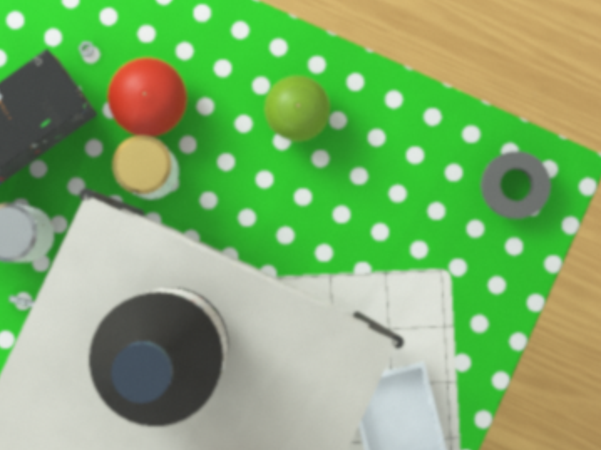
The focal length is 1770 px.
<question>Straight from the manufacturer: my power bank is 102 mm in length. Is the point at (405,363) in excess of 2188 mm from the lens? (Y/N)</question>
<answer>N</answer>
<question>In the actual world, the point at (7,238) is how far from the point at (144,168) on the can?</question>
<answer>about 138 mm</answer>
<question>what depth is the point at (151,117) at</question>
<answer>about 1651 mm</answer>
